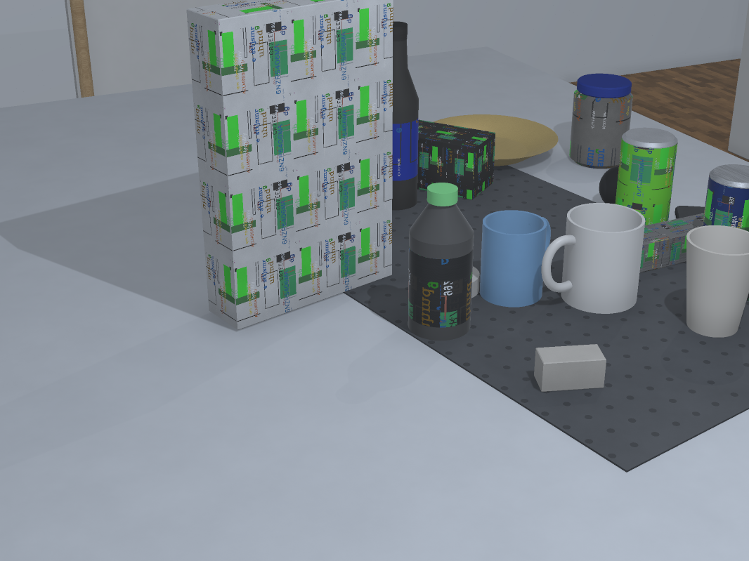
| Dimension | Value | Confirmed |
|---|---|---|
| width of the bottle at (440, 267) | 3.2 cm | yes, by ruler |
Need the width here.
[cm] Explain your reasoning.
True size ≈ 3.2 cm (your figure)
So the width is 3.2 cm.
